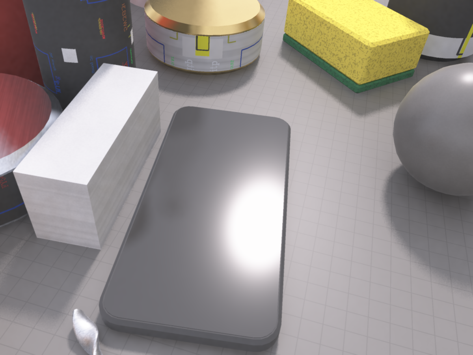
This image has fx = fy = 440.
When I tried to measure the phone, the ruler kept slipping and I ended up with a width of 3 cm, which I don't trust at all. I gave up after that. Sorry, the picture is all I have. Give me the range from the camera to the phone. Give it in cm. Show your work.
Physical size ≈ 6.8 cm
Opposite edges: (133, 214), (285, 237)
Apparent size = √((285 − 133)² + (237 − 214)²) = 154 px
Distance = focal length × physical size ÷ apparent size = 440 × 6.8 ÷ 154 = 19.4 cm
